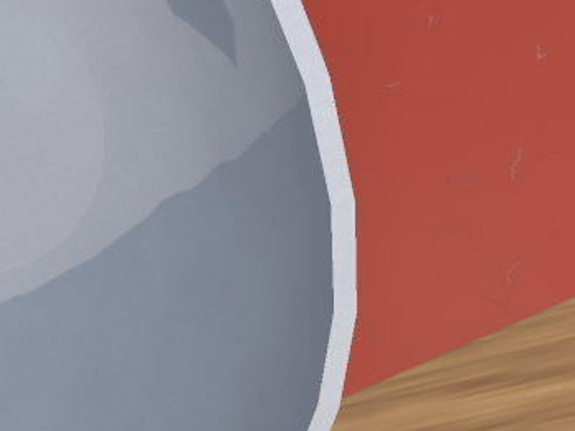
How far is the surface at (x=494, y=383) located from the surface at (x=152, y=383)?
8.4 centimetres

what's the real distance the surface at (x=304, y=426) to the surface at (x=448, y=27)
9 centimetres

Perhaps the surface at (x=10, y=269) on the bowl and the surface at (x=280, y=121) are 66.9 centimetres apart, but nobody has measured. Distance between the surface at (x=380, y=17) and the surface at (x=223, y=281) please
6.2 centimetres

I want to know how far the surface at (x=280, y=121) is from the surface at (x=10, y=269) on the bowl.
8.5 centimetres

